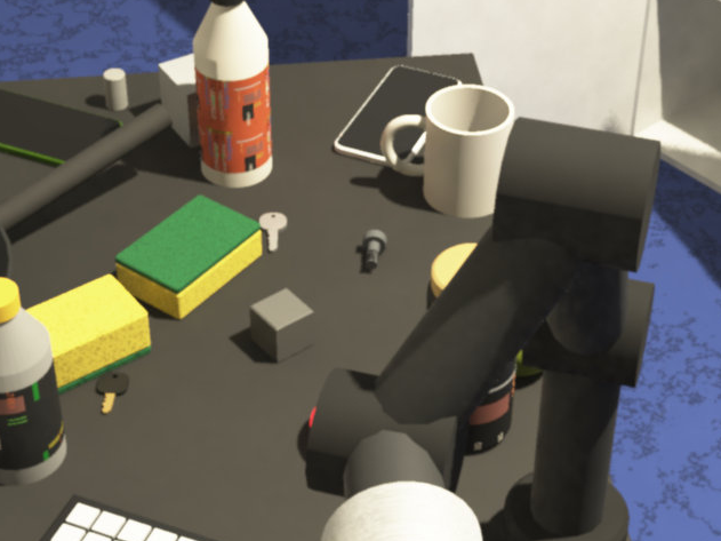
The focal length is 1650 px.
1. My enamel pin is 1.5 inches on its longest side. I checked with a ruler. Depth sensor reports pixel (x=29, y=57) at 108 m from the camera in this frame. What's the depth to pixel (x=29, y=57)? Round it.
108 m can't be right. It looks like about 108 inches.
